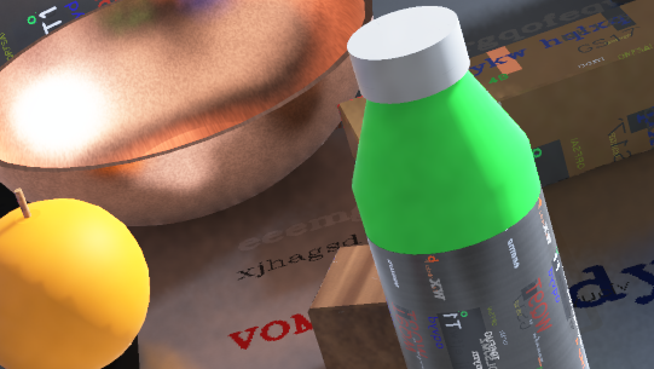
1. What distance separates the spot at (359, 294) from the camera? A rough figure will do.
65 centimetres
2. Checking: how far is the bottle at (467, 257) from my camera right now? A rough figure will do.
57 centimetres
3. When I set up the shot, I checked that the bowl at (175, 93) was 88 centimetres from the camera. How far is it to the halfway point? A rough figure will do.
44 centimetres
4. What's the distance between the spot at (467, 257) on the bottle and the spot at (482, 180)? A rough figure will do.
2 centimetres
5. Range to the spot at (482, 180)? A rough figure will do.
56 centimetres
